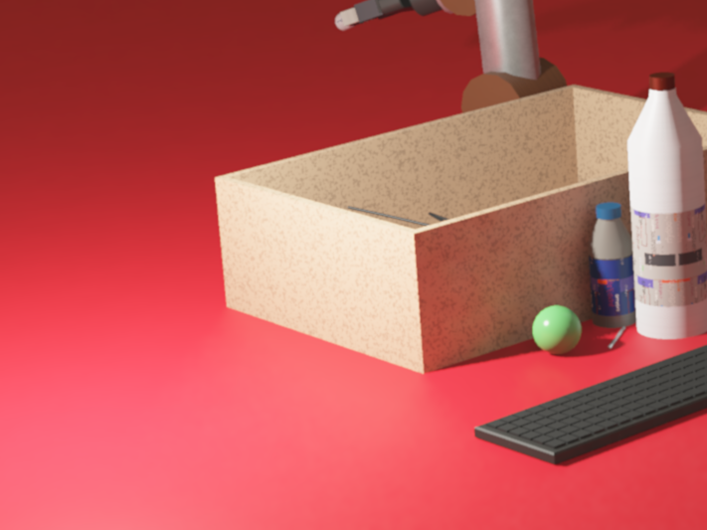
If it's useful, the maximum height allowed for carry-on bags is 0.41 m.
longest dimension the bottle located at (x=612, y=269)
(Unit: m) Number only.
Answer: 0.15
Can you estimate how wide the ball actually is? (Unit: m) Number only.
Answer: 0.05
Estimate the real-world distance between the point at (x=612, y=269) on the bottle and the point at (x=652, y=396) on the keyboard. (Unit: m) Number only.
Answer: 0.31
